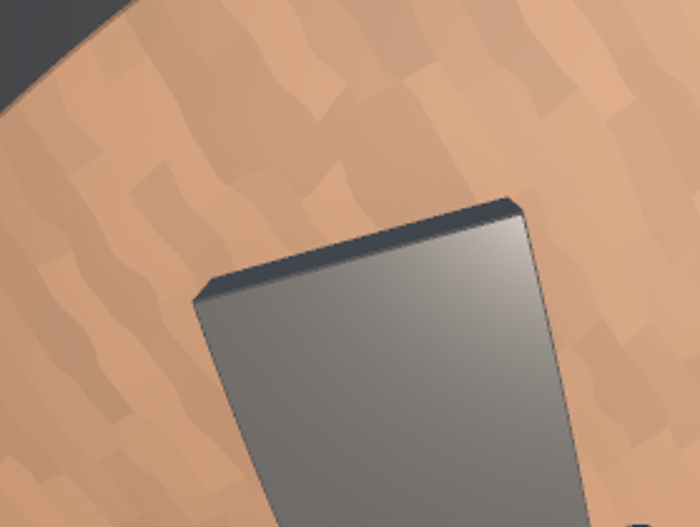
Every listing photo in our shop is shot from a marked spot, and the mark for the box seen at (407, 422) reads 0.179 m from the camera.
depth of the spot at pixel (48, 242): 0.196 m
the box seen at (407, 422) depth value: 0.179 m
